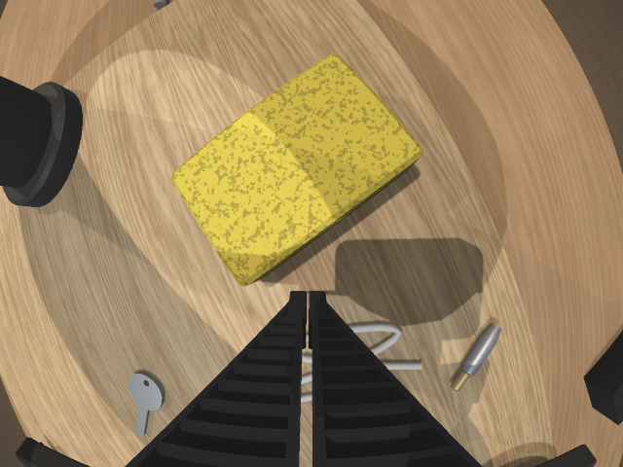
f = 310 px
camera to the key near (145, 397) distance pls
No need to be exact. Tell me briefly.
Looks like 0.14 m.

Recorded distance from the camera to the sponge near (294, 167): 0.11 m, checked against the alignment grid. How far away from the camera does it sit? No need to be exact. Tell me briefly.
Based on your figure, 0.11 m.

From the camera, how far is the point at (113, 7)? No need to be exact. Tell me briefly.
0.16 m.

